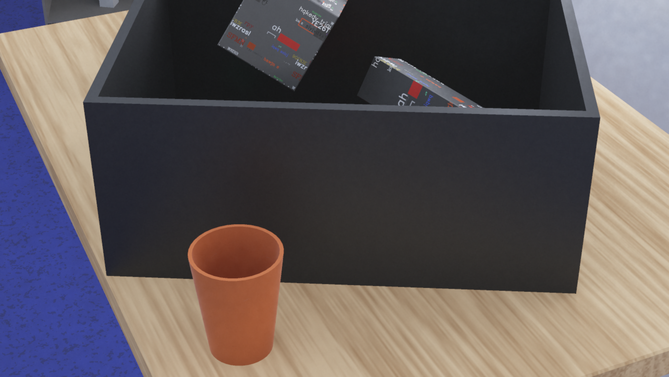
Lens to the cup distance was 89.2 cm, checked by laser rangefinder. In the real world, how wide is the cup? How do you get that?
Distance: about 89.2 cm (given)
Opposite edges: (196, 290), (278, 299)
Apparent size = sqrt((278 - 196)^2 + (299 - 290)^2) = 82 px
Focal length: about 1190 px
Physical size = distance * apparent size / focal length = 89.2 * 82 / 1190 = 6.1 cm
